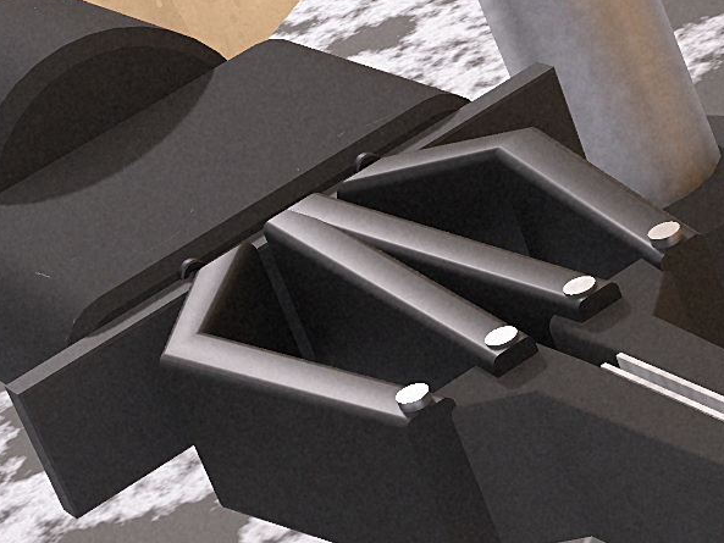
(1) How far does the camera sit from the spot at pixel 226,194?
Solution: It's about 17.7 inches away.
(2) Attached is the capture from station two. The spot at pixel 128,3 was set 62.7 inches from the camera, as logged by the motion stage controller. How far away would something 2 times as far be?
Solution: That would be 125.4 inches.
